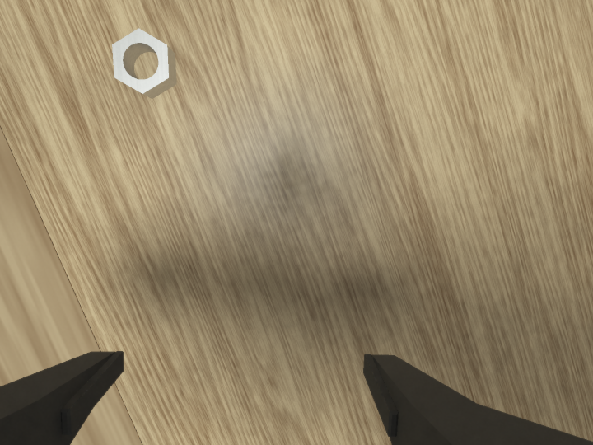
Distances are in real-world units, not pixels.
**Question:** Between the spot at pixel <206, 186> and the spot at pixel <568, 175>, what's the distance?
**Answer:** 19.8 cm.

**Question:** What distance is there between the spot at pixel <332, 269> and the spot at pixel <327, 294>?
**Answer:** 1.5 cm.

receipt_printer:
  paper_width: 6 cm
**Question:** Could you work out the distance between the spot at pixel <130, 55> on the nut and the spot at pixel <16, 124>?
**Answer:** 7.1 cm.

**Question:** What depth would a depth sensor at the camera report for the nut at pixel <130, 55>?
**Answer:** 18.3 cm.

